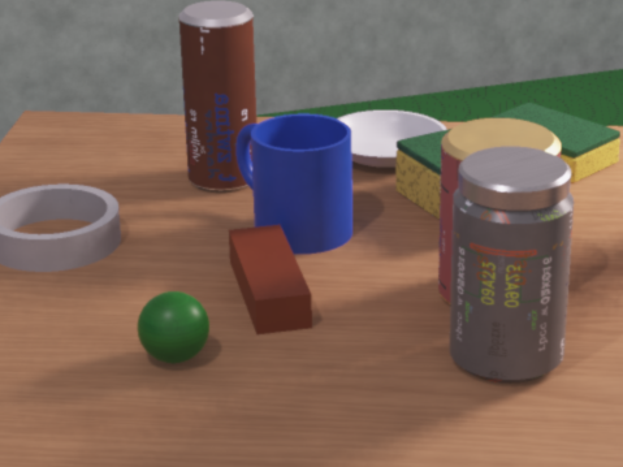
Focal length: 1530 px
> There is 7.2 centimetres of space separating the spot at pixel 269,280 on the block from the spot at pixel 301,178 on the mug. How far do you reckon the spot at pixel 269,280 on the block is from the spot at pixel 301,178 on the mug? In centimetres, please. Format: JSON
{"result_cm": 7.2}
